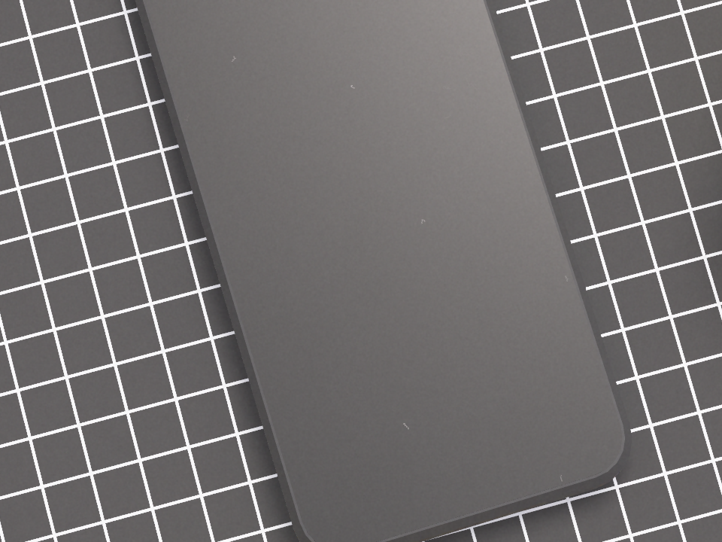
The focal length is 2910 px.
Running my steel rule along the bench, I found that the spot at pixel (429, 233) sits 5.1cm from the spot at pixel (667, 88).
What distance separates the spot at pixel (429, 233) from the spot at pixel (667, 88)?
5.1cm
